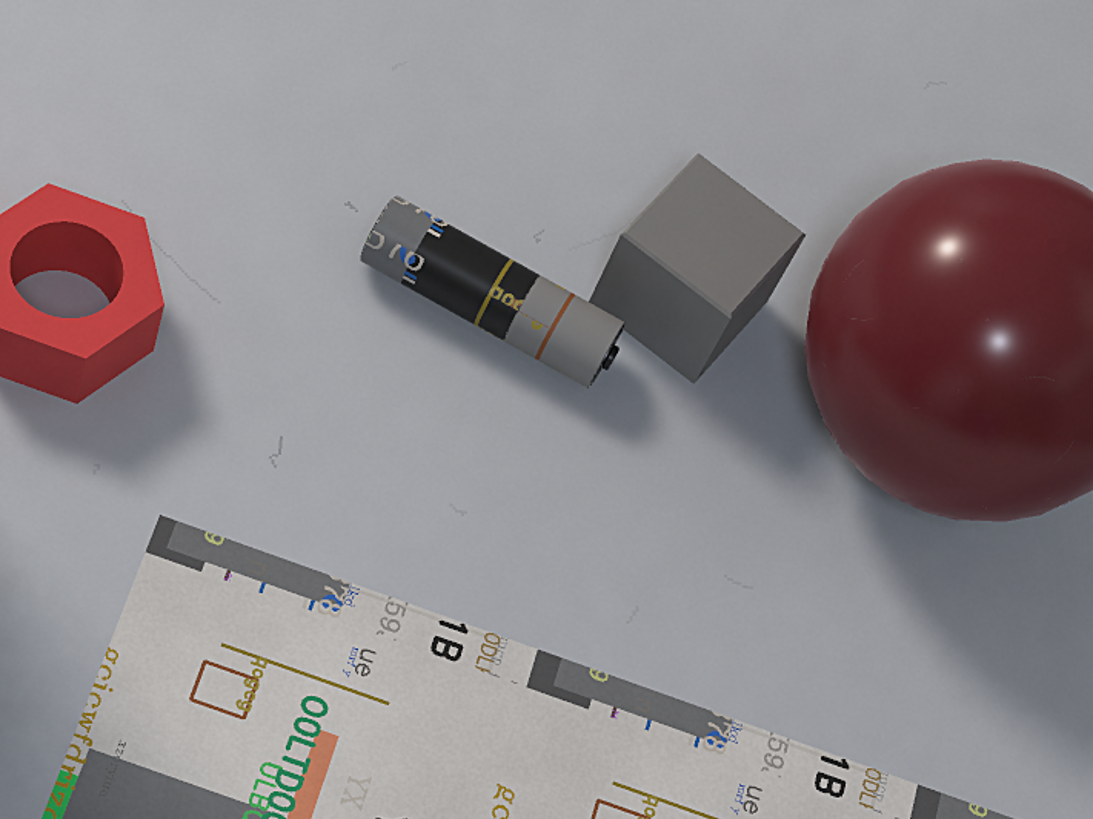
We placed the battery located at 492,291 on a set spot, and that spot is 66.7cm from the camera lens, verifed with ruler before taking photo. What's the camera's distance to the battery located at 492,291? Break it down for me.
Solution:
Depth ≈ 66.7 cm (as stated)
There's nothing to calculate: the depth is 66.7 cm.
